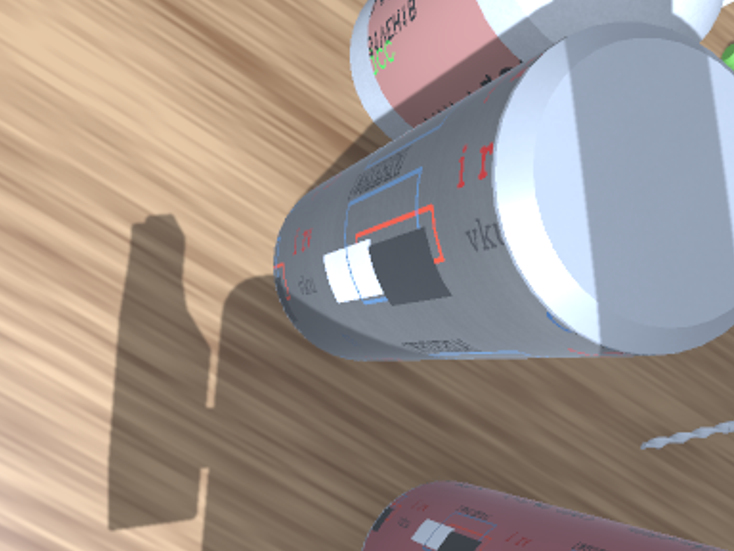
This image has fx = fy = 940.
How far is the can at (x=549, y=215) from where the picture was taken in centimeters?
14 cm
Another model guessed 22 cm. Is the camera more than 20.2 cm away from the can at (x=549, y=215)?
nope
